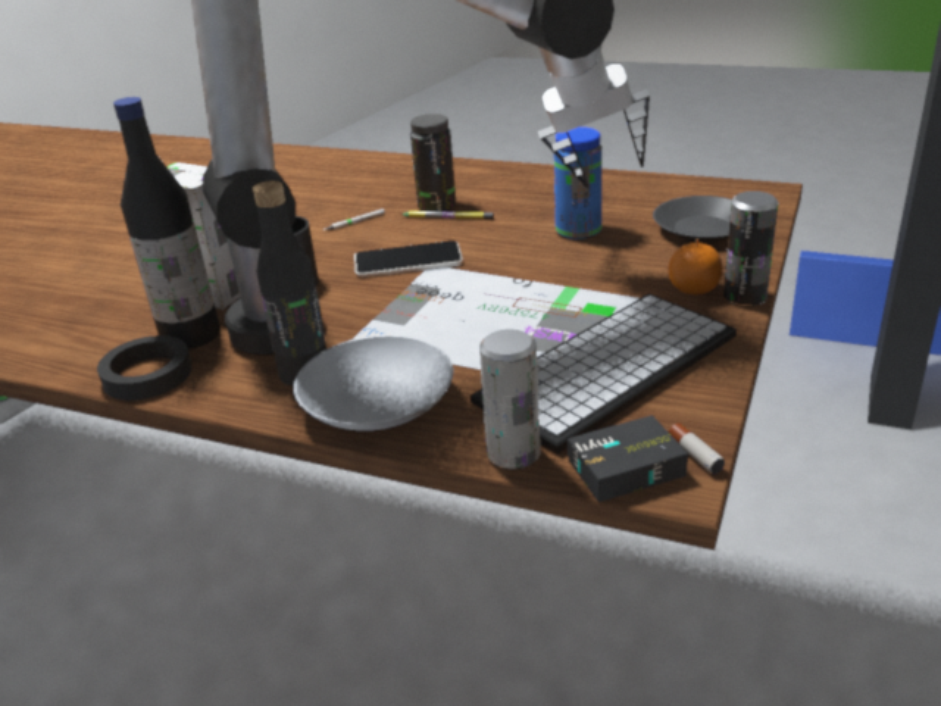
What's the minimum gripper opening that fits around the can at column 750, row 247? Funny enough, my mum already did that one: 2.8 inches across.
2.8 inches.
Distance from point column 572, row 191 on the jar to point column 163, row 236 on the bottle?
About 30.4 inches.
